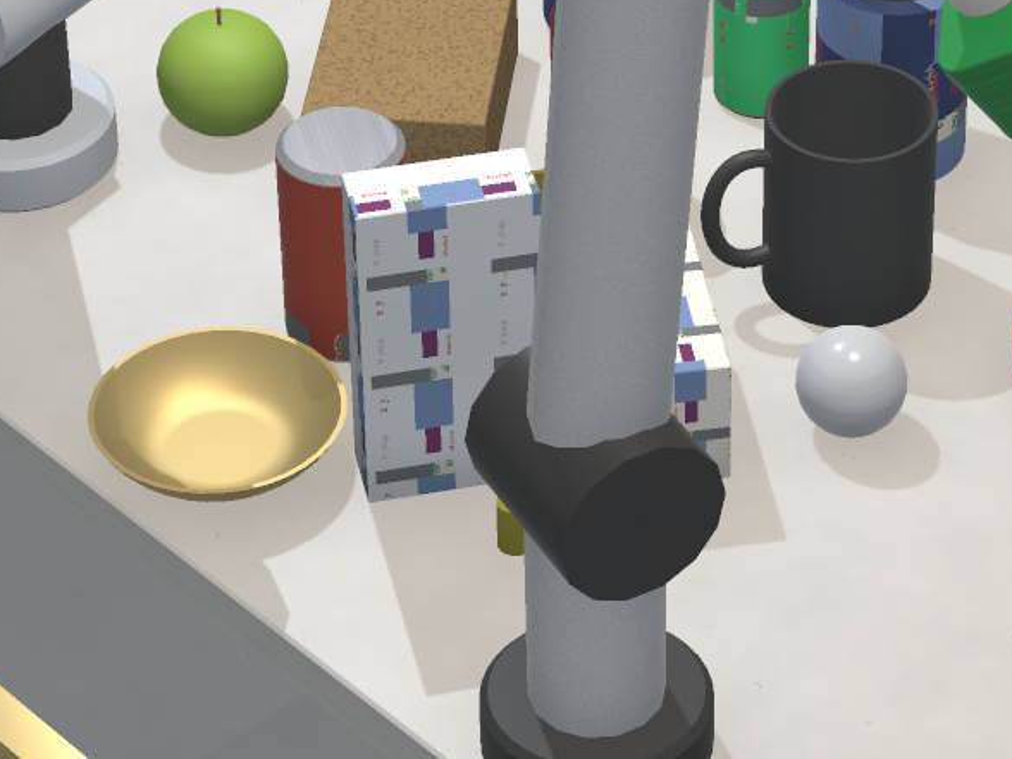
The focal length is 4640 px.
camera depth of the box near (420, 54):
253 cm.
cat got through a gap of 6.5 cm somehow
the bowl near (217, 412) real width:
13 cm.
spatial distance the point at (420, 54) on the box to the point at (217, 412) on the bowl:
26 cm.
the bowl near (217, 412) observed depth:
236 cm.
